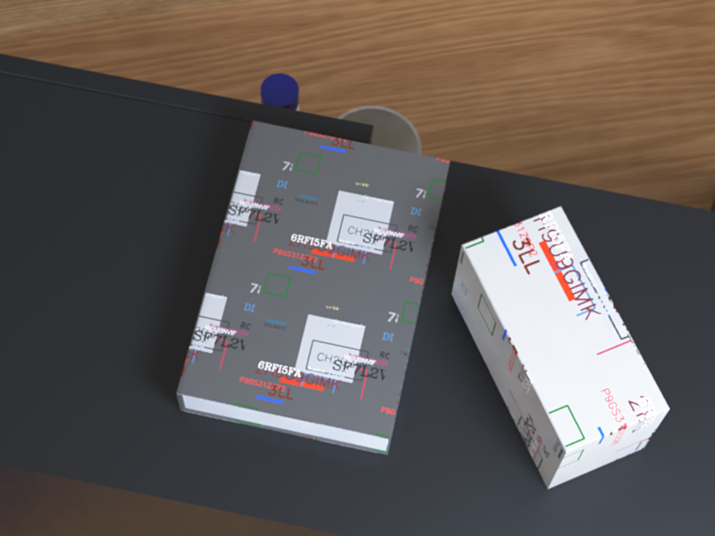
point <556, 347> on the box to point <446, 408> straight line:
9.3cm
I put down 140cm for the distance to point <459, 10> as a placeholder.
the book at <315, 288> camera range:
90.9cm
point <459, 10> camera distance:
150.9cm
